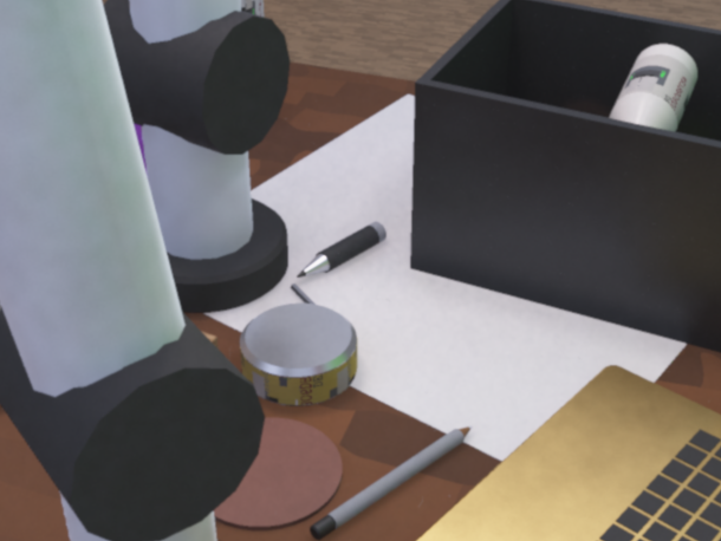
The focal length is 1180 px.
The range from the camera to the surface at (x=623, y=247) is 34.6 inches.
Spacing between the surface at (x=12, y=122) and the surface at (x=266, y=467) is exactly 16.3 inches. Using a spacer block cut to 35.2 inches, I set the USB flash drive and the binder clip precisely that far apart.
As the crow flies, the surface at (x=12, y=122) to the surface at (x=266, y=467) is 16.3 inches.
